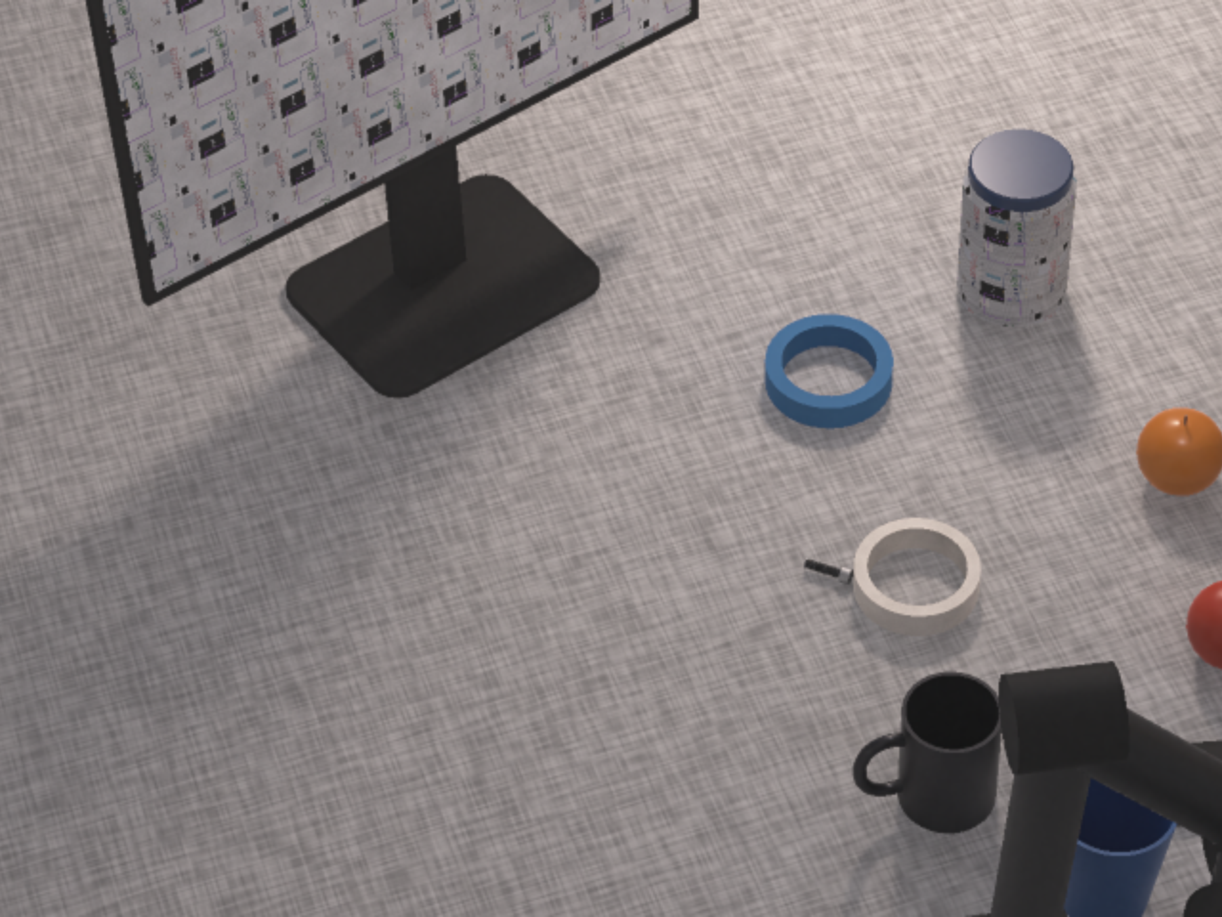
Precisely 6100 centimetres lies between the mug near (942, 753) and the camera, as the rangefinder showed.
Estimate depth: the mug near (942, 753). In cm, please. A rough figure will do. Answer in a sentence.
About 247 centimetres, going by the photo. Is 6100 centimetres a typo?
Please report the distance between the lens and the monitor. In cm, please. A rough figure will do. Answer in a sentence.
The camera is 269 centimetres from the monitor.
